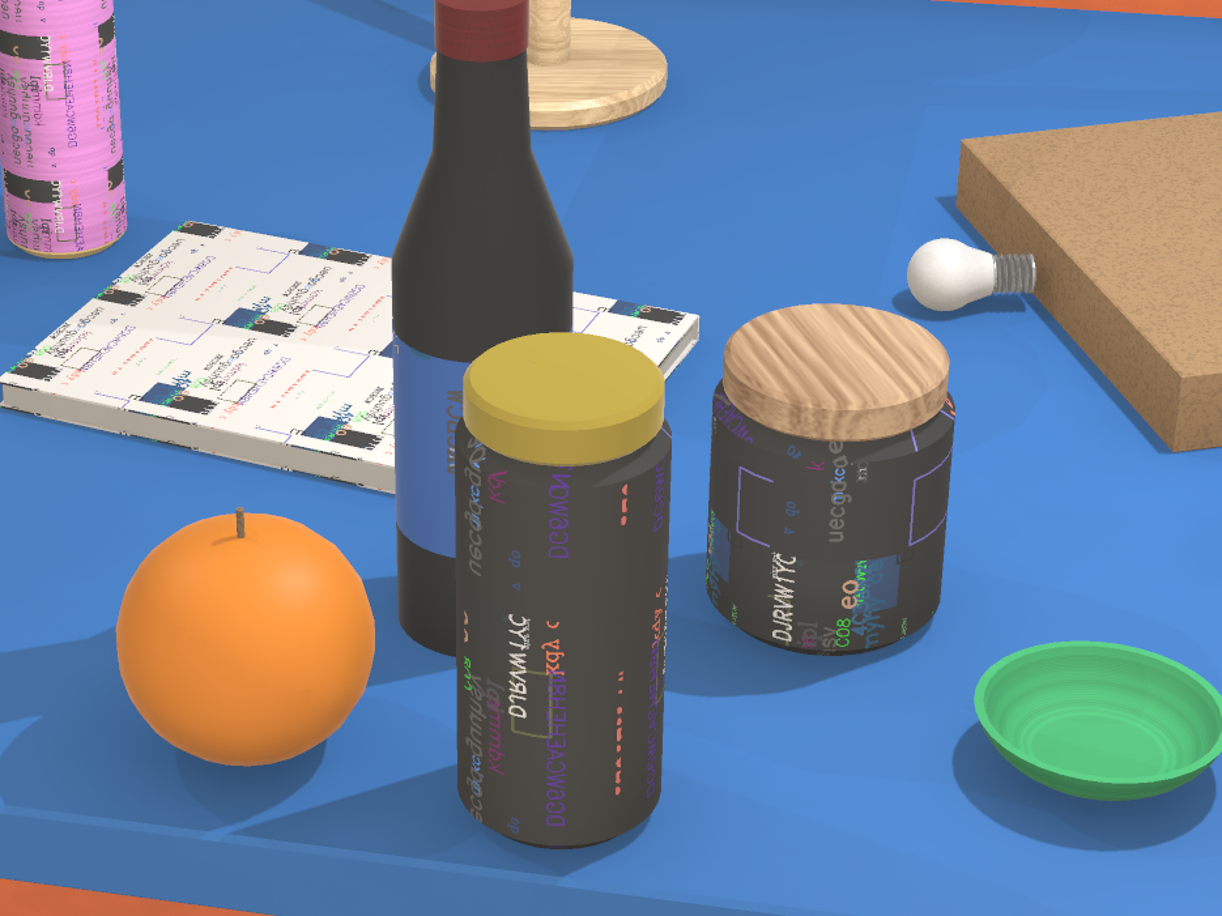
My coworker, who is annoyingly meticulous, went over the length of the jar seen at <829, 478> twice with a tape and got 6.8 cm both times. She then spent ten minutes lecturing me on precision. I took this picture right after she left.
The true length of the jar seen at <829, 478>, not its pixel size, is 6.8 cm.
